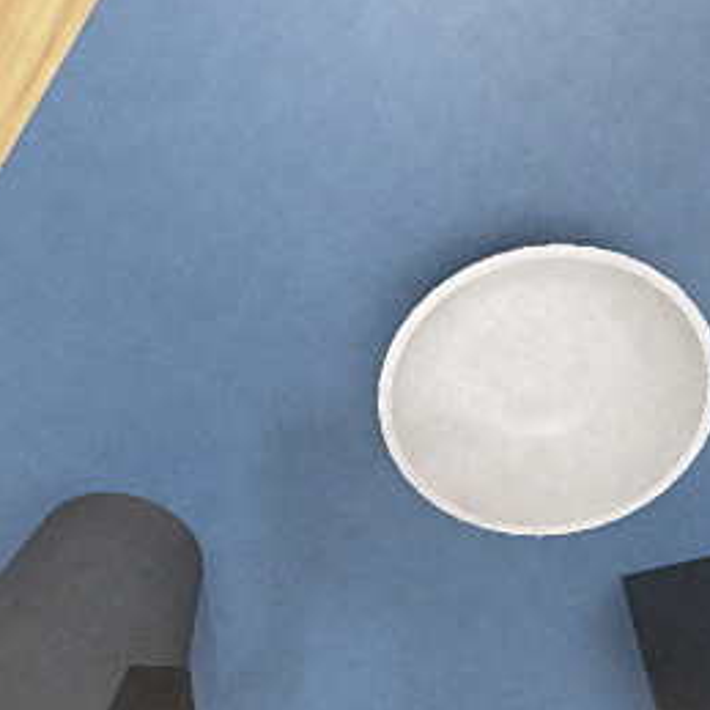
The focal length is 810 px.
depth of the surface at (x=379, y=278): 226 mm
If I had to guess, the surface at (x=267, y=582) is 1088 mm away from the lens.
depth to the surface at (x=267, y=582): 284 mm
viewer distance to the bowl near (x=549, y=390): 236 mm
